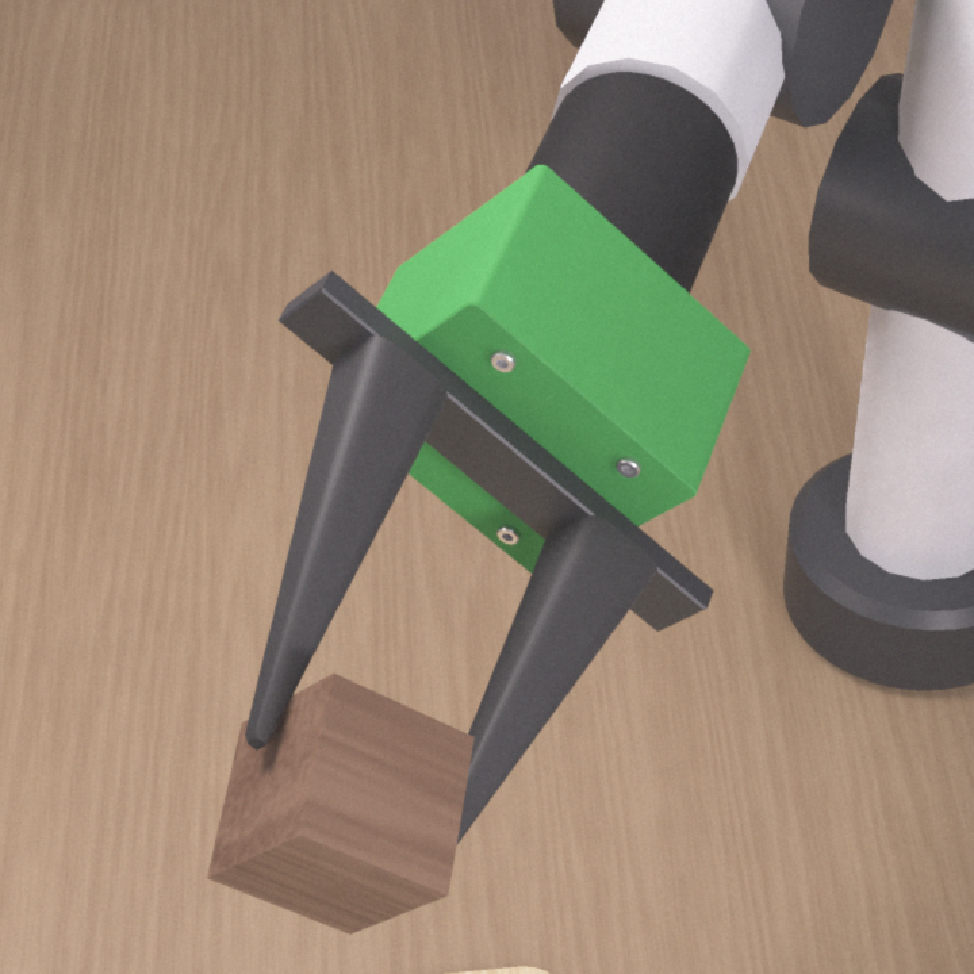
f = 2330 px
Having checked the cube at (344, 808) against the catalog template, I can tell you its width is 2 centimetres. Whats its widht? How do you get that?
Physical size = 2.0 cm, as given
No estimate is needed, so the answer is 2.0 cm.
